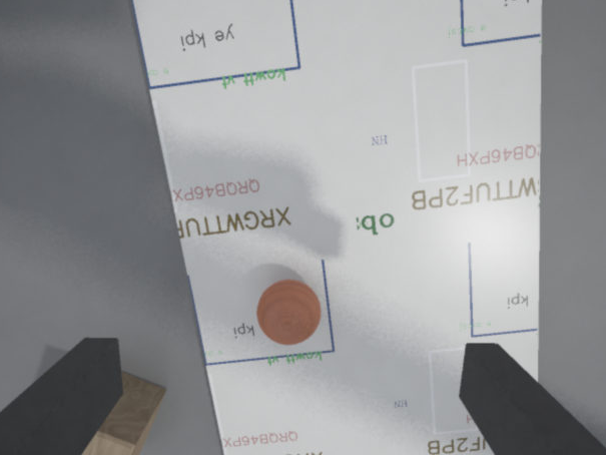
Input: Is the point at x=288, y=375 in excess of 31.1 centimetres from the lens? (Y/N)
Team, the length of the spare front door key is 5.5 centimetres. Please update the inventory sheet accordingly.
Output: N.
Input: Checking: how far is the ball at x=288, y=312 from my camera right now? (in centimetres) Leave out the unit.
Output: 16.7
